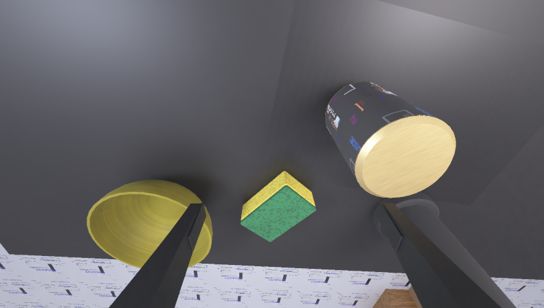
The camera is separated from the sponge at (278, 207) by 284 mm.
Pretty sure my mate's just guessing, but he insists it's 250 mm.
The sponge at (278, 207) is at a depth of 284 mm.
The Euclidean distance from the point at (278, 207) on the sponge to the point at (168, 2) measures 248 mm.
